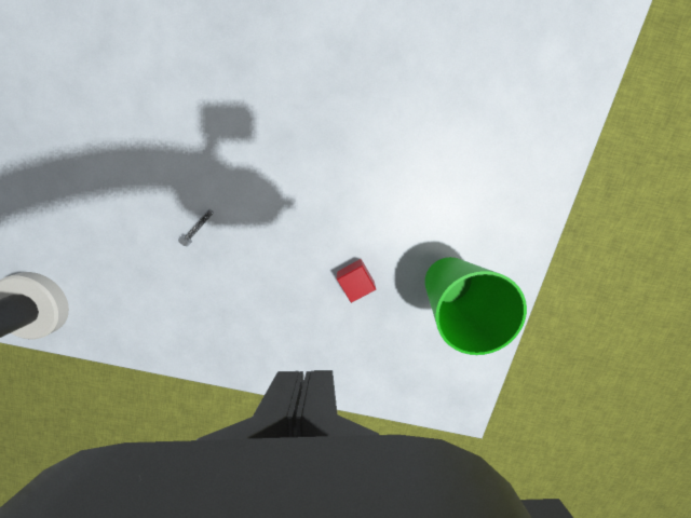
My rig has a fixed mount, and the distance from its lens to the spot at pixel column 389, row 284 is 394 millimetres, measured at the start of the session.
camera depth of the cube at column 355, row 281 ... 360 millimetres.
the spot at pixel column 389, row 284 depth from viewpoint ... 394 millimetres.
